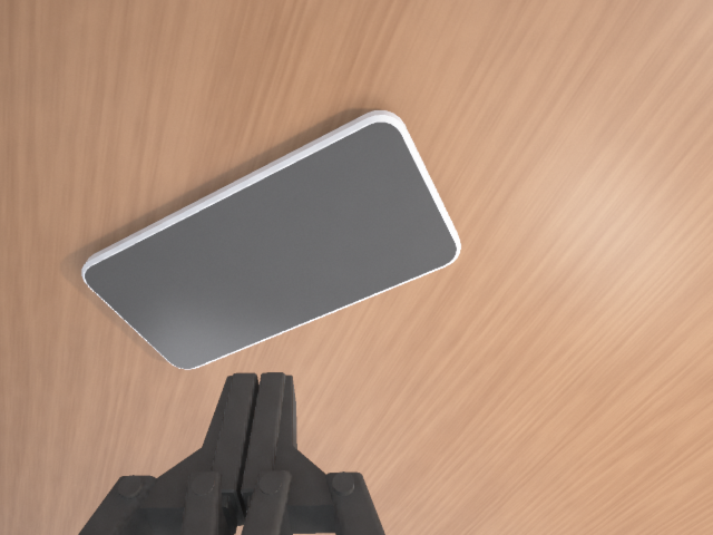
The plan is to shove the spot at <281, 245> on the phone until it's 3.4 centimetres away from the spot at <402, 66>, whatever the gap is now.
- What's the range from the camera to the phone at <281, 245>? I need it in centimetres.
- around 21.7 cm
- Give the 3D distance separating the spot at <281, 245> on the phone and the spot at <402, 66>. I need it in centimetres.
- around 8.5 cm
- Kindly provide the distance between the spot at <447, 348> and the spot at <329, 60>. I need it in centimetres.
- around 15.2 cm
